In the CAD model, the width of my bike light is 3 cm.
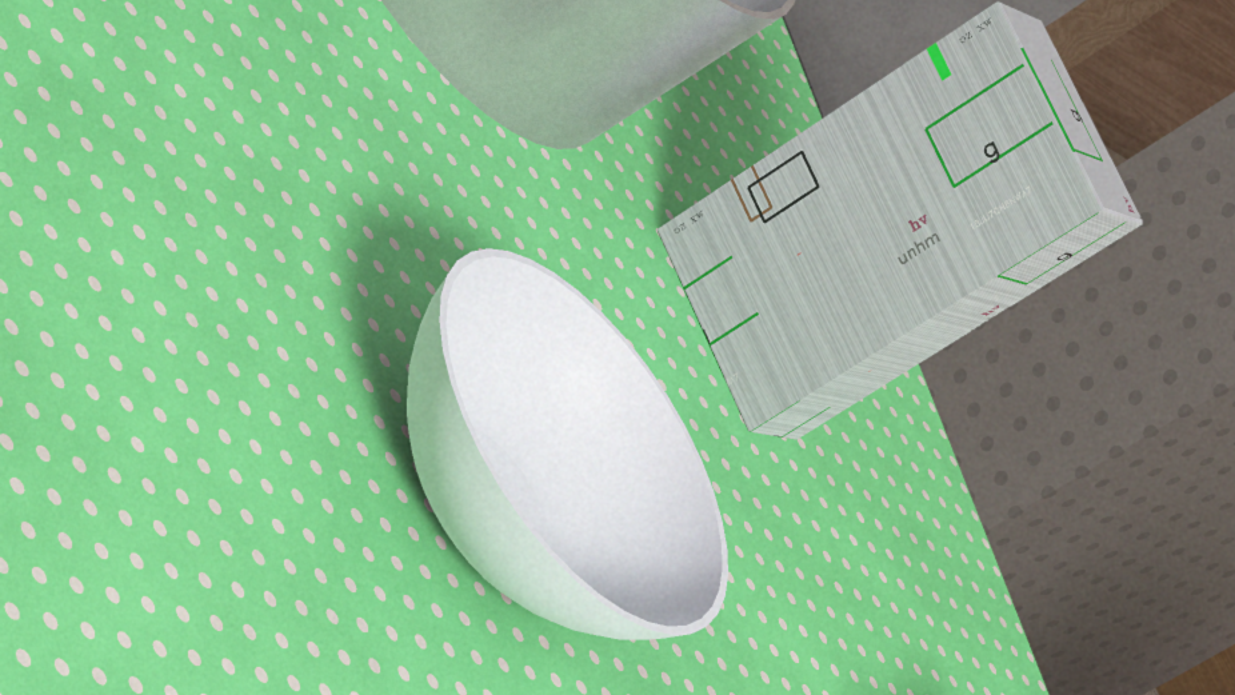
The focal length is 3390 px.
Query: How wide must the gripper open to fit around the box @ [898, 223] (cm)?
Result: 10 cm or so.
